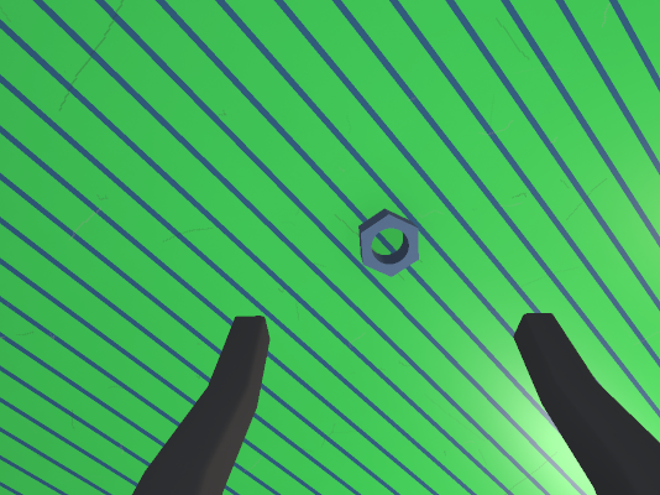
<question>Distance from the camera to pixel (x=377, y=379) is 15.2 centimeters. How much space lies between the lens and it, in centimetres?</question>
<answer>15.2</answer>
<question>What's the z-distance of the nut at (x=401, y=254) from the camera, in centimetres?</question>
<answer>13</answer>
